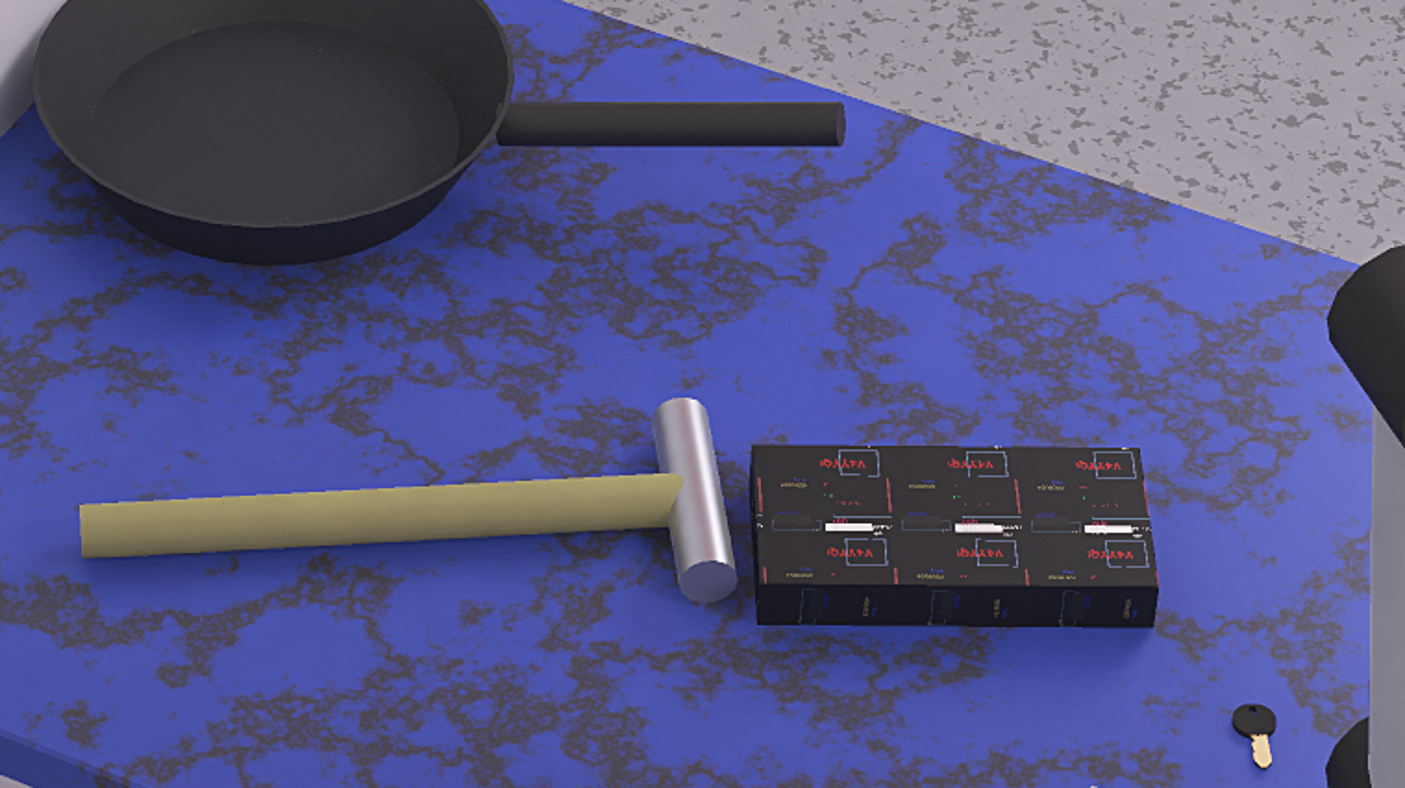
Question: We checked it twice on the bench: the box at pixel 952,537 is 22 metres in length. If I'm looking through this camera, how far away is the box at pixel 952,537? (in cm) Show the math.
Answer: 22 metres can't be right, so I'll go by the picture.
True size ≈ 18.2 cm
Opposite edges: (751, 534), (1151, 538)
Apparent size = √((1151 - 751)² + (538 - 534)²) = 400 px
Focal length ≈ 5120 px
Depth = focal length × true size / apparent size = 5120 × 18.2 / 400 = 233.0 cm
